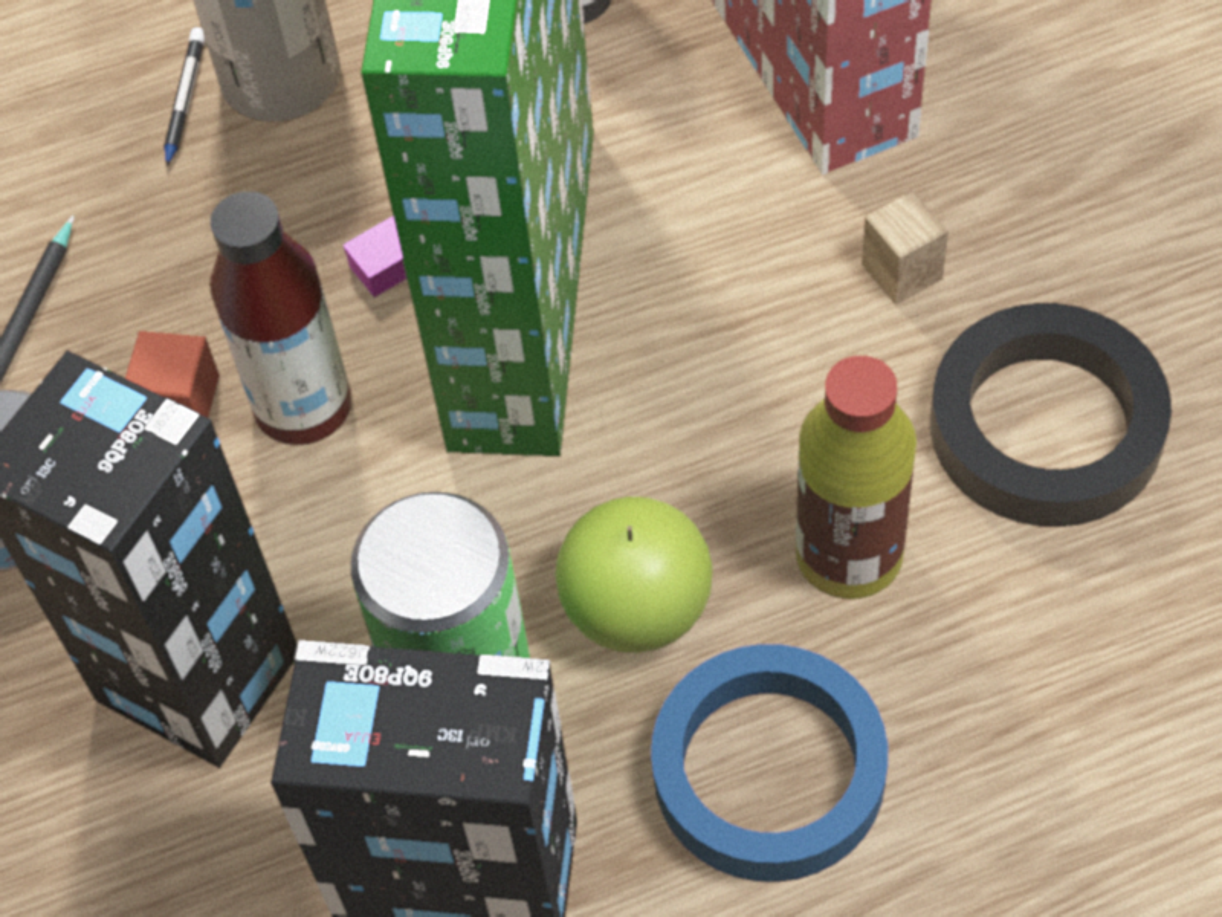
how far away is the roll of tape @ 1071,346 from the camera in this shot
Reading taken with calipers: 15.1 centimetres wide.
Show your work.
Actual size = 15.1 cm (as stated)
Opposite edges: (931, 414), (1170, 414)
Apparent size = 1170 − 931 = 239 px
Focal length ≈ 2290 px
Depth = focal length × actual size ÷ apparent size = 2290 × 15.1 ÷ 239 = 144.7 cm
